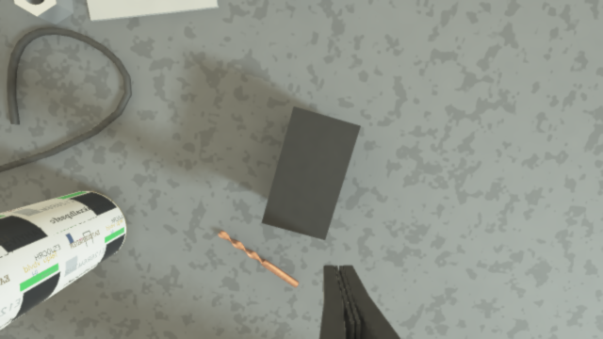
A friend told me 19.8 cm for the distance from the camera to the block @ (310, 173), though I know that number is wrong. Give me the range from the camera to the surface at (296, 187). 15.1 cm from the camera.
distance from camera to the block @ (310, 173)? The camera is 15 cm from the block @ (310, 173).
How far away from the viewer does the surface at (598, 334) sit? It's roughly 22 cm from the lens.
